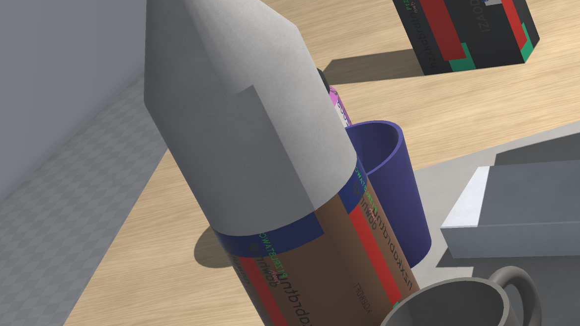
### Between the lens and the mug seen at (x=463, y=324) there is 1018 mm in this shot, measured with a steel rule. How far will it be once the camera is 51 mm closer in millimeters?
967

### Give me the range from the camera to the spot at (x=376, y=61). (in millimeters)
1668

